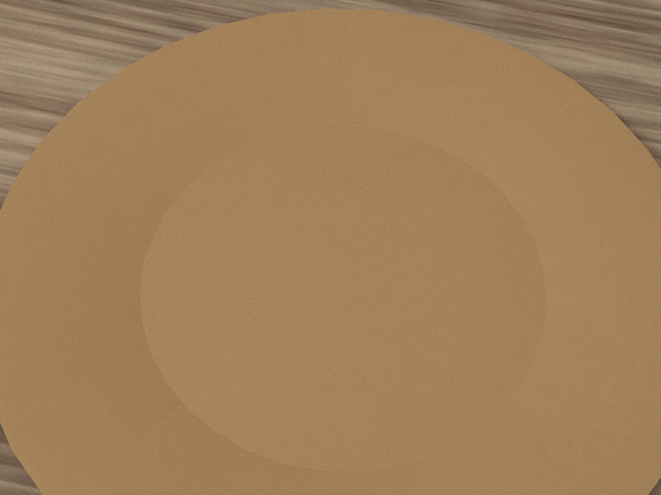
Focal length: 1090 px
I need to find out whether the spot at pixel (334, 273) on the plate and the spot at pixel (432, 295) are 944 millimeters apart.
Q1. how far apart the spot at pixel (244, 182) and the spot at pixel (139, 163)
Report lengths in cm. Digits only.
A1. 4

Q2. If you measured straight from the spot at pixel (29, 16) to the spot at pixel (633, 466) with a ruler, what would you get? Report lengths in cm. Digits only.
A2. 30.3

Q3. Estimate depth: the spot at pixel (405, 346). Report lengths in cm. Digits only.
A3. 37

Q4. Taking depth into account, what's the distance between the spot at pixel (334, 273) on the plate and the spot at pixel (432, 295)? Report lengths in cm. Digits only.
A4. 3.5

